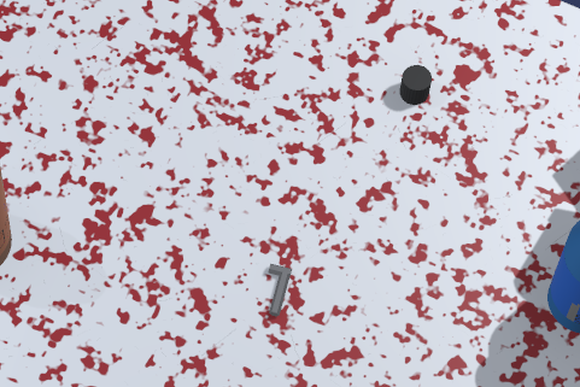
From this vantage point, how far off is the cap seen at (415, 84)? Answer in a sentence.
The camera is 152 centimetres from the cap seen at (415, 84).
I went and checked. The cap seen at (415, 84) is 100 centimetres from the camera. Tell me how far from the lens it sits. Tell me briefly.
Based on your figure, 100 centimetres.
